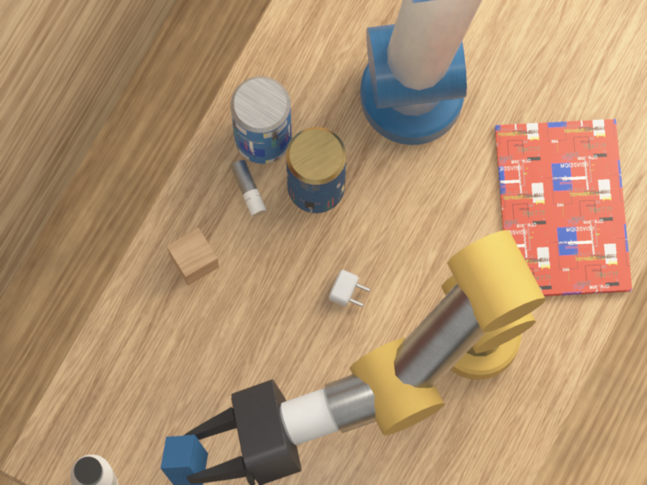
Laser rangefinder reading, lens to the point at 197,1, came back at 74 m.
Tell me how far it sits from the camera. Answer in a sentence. 74 m can't be right. It looks like about 3.27 m.
